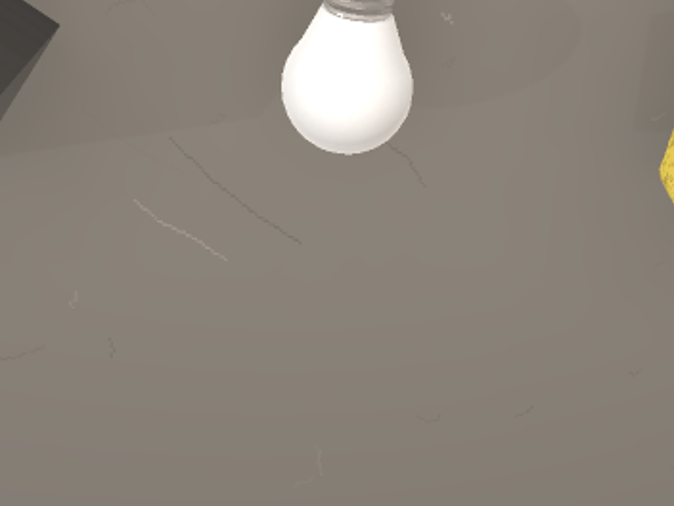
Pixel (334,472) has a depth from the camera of 9.2 in.
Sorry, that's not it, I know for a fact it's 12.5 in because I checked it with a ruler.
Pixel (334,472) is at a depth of 12.5 in.
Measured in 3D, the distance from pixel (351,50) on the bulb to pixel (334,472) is 6.1 in.
